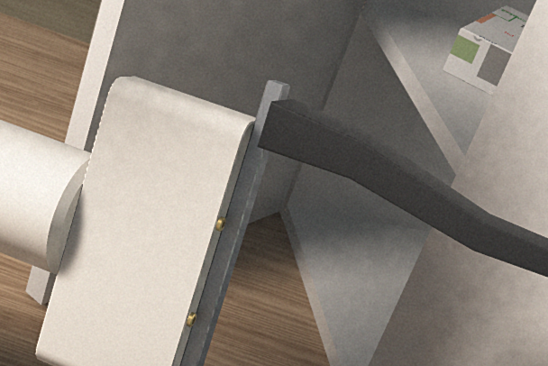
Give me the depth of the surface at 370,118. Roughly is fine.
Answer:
About 31 in.
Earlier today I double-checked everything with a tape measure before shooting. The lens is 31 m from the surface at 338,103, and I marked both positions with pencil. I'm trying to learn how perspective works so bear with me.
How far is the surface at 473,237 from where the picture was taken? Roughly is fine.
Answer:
About 14 in.
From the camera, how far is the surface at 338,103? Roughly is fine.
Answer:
Roughly 31 in. The 31 m figure must have the wrong number or unit.
